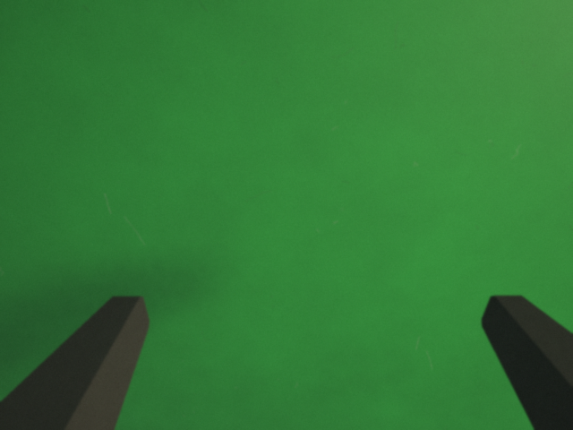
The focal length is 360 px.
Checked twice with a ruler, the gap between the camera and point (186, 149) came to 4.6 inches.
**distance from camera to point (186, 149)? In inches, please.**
4.6 inches

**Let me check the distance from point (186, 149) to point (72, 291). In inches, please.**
Approximately 3.3 inches

